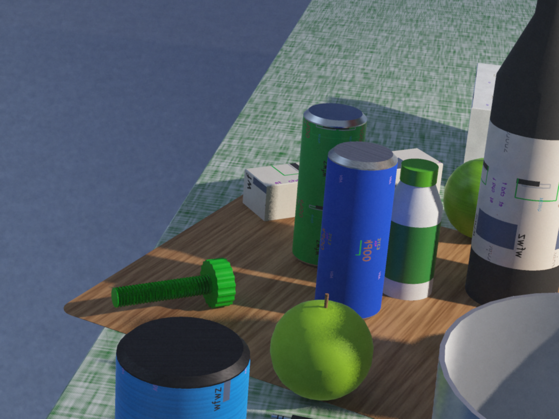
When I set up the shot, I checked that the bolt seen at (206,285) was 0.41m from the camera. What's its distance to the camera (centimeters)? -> 41 centimetres.
